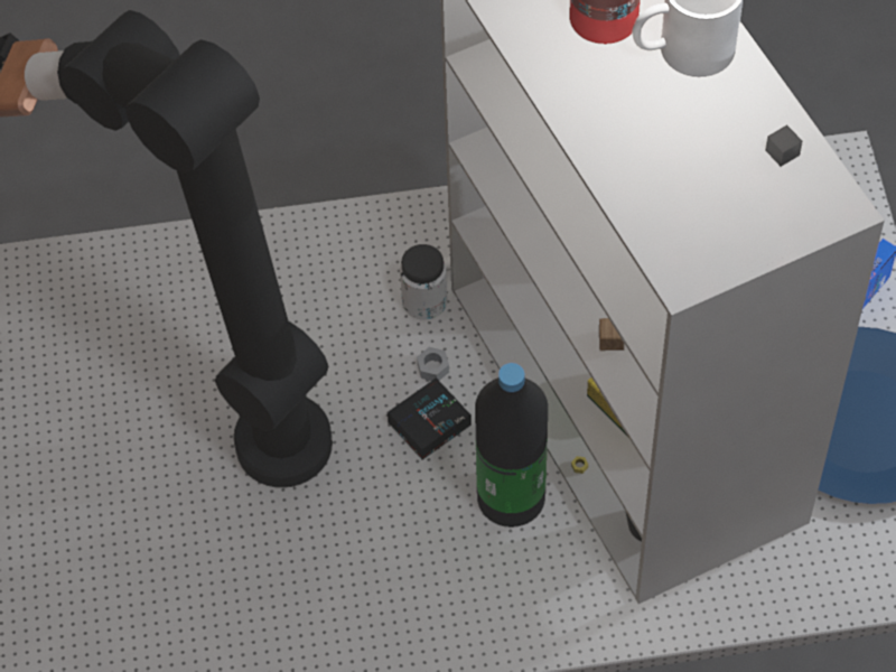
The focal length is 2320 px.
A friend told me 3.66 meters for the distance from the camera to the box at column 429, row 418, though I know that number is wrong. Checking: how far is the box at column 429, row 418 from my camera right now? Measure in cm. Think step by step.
True size ≈ 8.8 cm
Opposite edges: (402, 437), (456, 399)
Size in pixels = √((456 - 402)² + (437 - 399)²) = 66 px
Depth = focal length × true size / size in pixels = 2320 × 8.8 / 66 = 309.3 cm
